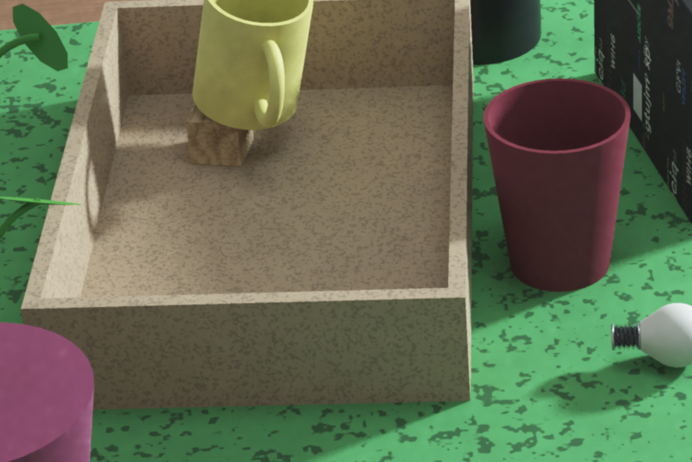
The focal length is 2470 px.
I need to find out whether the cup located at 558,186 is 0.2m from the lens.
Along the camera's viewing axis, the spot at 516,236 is 1.54m out.
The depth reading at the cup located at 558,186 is 1.5m.
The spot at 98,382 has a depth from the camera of 1.47m.
